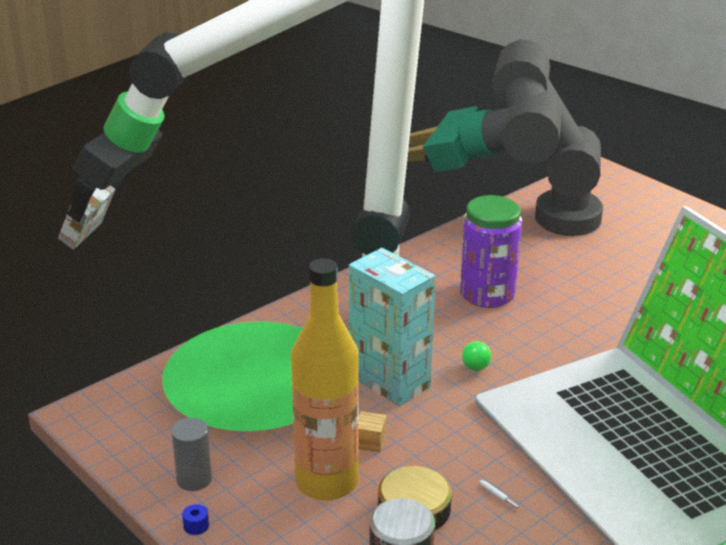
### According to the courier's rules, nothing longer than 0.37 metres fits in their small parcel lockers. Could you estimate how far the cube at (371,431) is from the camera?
1.44 metres.

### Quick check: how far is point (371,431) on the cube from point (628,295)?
0.53 metres.

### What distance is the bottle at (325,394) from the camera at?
1.3 metres.

